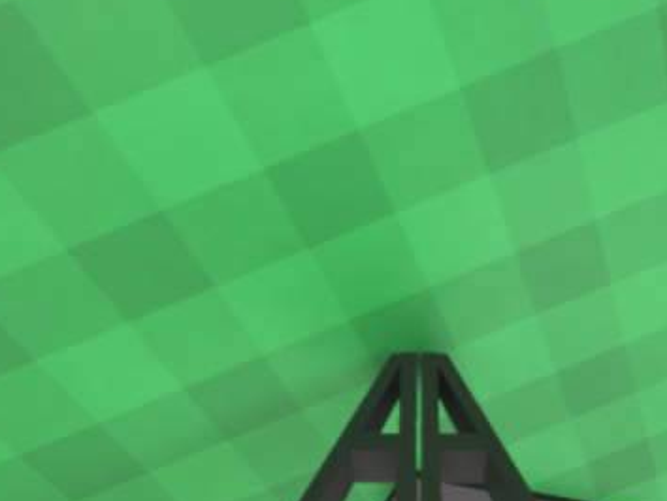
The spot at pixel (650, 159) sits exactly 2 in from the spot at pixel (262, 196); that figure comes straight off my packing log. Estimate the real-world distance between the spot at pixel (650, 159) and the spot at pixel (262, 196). 2 in
